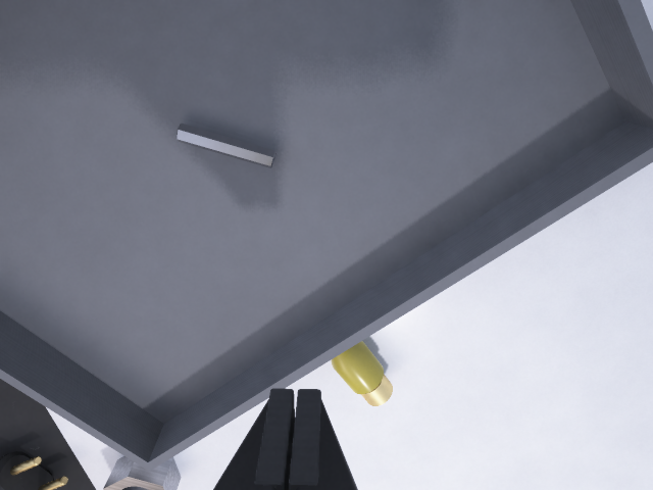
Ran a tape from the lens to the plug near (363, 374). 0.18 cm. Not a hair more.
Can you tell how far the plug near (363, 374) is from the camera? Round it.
It looks closer to 0.18 m, so I'd double-check that 0.18 cm.
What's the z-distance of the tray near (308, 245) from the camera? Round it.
It's roughly 0.16 m from the lens.
